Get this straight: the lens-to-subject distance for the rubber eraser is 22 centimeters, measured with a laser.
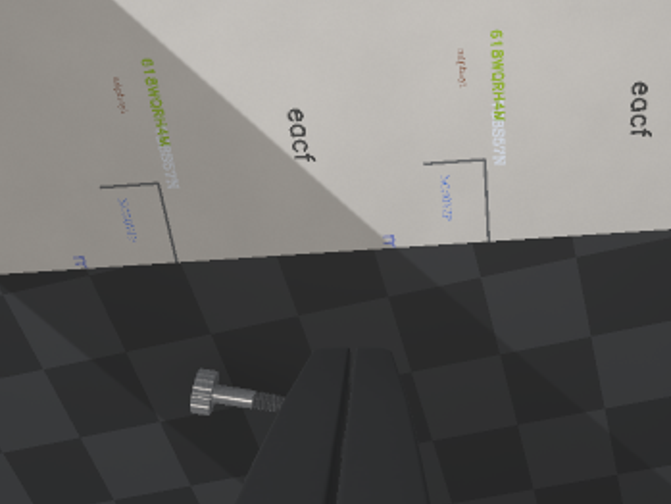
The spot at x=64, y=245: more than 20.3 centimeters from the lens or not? Yes
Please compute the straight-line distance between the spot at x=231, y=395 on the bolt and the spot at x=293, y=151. About 8.5 centimeters
